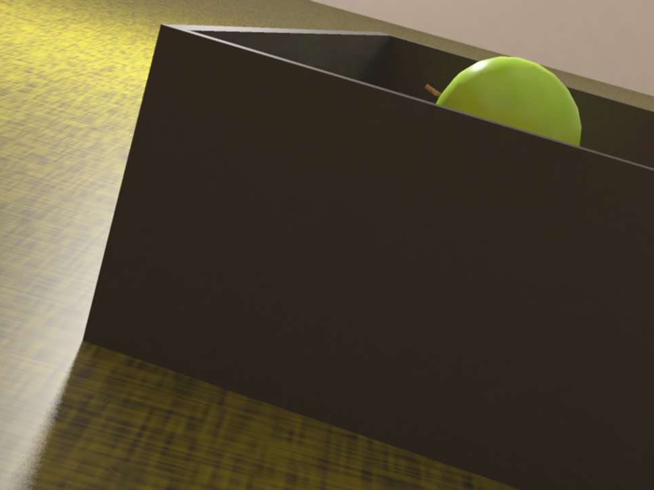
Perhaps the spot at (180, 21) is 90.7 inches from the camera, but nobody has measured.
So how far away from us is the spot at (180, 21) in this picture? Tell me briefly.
The distance between the lens and the spot at (180, 21) is 83.6 inches.
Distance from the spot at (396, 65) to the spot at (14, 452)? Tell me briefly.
The 3D distance between the spot at (14, 452) and the spot at (396, 65) comes to 19.8 inches.
